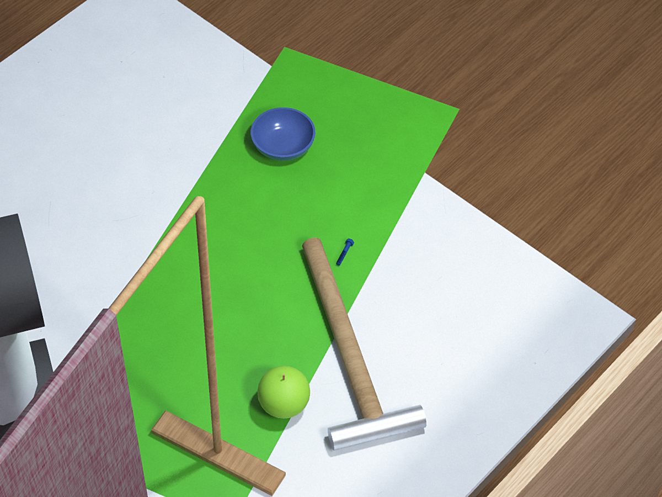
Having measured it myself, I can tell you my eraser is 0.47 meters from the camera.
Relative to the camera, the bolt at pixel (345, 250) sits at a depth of 2 meters.
